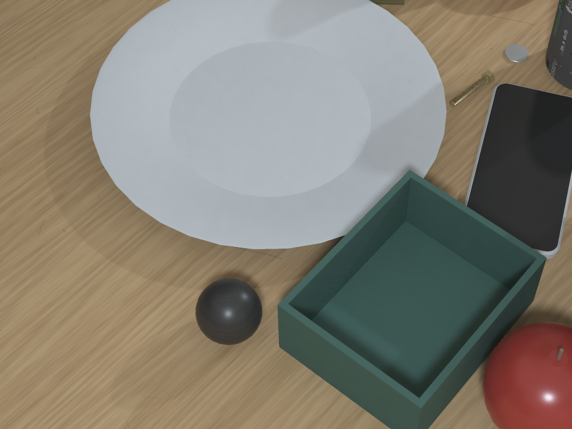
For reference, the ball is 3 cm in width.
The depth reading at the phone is 61 cm.
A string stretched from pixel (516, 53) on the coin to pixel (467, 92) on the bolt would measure 5 cm.
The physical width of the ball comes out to 3 cm.
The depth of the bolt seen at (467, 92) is 64 cm.
